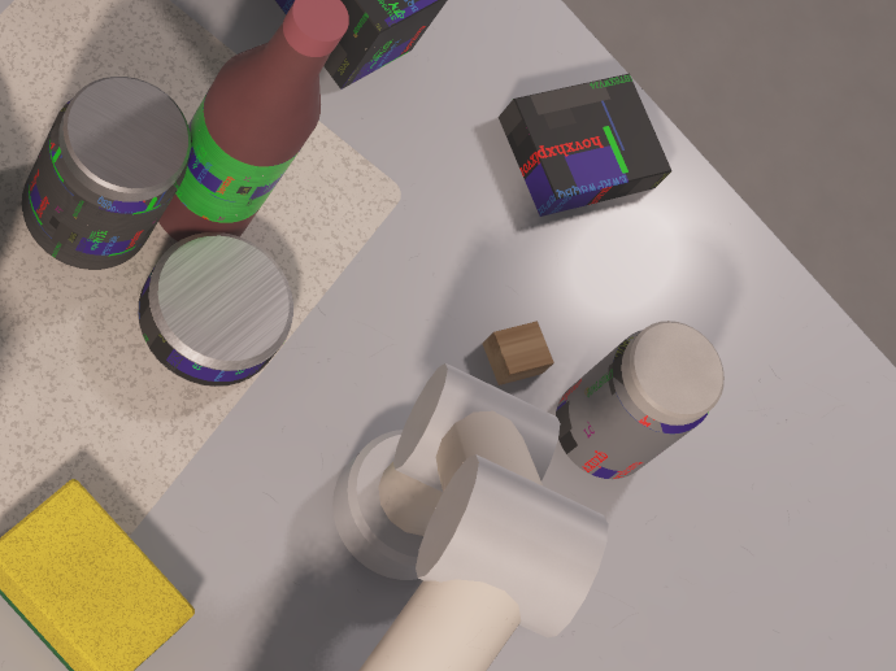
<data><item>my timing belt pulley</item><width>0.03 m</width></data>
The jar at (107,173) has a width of 0.07 m.
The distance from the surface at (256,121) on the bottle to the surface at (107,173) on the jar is 0.09 m.
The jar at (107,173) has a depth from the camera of 1.25 m.
